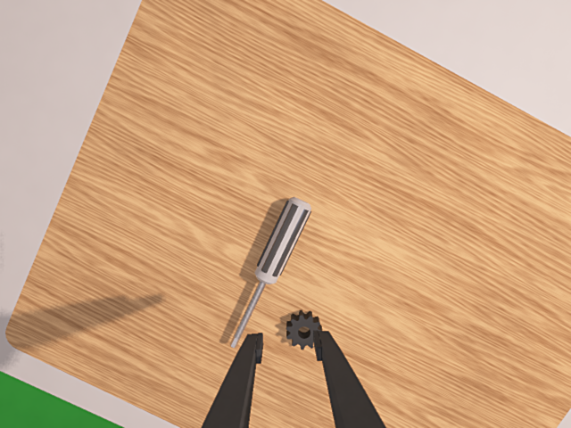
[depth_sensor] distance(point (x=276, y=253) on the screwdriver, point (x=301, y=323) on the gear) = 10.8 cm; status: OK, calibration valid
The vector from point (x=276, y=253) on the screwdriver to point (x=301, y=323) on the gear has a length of 10.8 cm.
